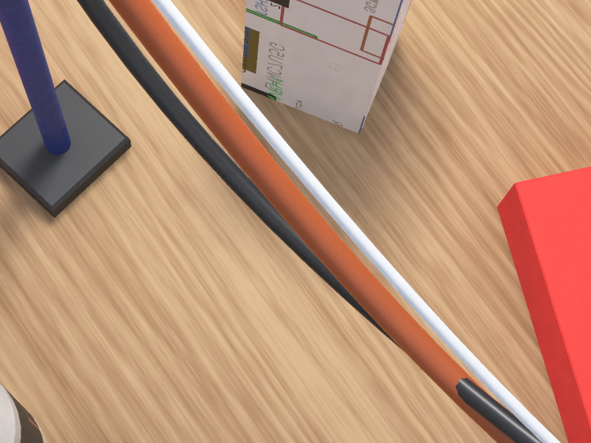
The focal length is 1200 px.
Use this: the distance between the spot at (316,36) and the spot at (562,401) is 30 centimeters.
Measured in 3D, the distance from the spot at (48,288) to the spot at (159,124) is 14.3 centimeters.
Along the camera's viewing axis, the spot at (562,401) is 81.5 centimeters out.
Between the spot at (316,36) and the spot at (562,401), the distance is 30 centimeters.
